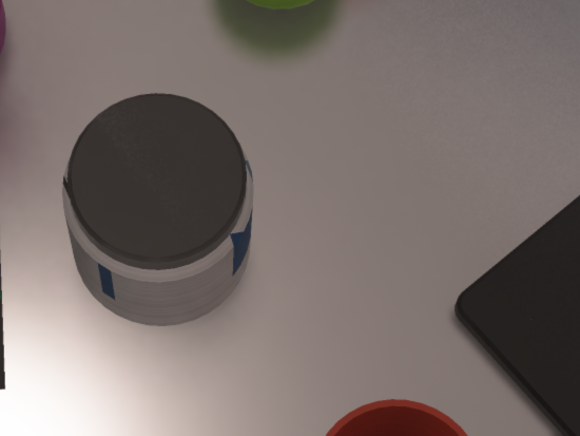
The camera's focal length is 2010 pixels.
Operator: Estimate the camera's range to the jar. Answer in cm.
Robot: ~88.1 centimetres.
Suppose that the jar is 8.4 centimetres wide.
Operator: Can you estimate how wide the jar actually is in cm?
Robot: 8.4 centimetres.
